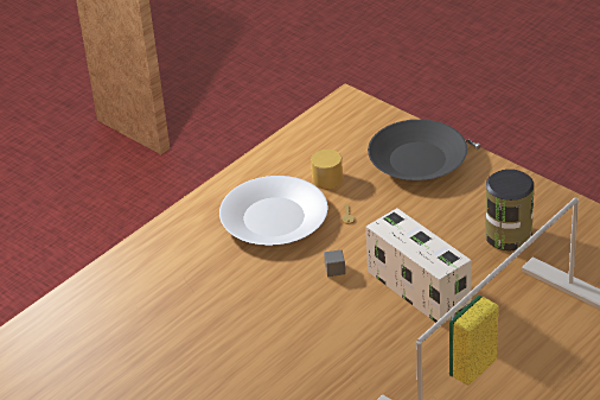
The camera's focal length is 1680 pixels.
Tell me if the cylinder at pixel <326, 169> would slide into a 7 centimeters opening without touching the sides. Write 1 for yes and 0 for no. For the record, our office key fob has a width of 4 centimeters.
1
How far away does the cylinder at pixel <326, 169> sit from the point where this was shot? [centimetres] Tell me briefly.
The cylinder at pixel <326, 169> sits 271 centimeters from the camera.
